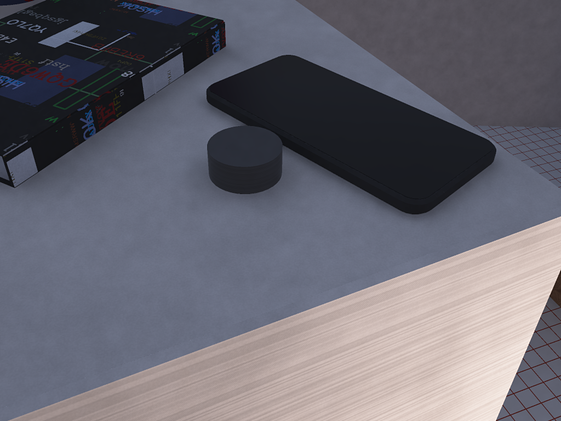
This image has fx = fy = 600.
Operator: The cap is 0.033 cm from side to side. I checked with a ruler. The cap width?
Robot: 0.033 cm can't be right. It looks like about 0.033 m.
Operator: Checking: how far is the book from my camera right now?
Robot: Approx. 0.329 m.
